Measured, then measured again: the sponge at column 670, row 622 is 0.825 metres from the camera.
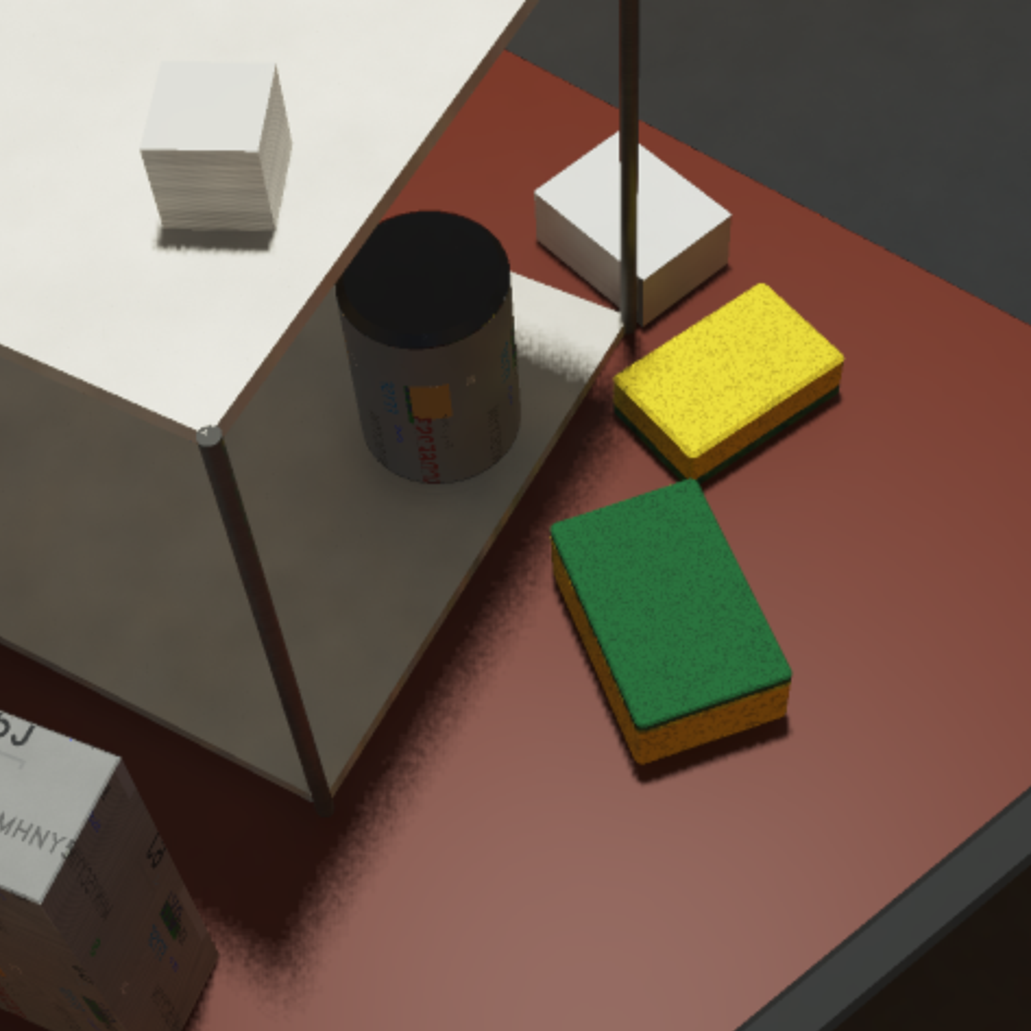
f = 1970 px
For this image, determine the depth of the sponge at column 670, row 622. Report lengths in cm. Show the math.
Depth ≈ 82.5 cm (given)
No estimate is needed, so the answer is 82.5 cm.
